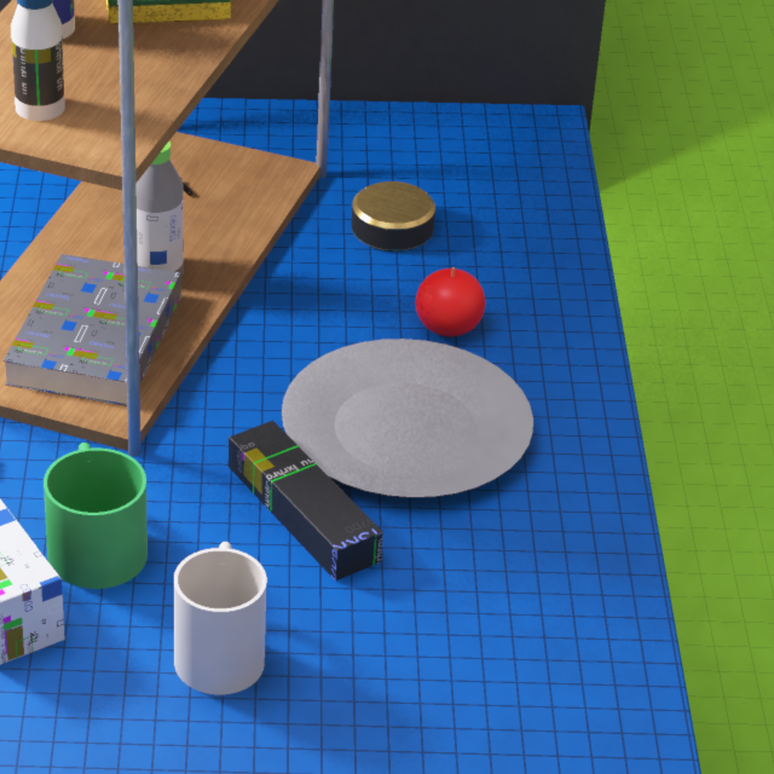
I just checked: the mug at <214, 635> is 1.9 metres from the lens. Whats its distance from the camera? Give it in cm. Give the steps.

Depth = 190.0 cm (as stated)
Answer: 190.0 cm
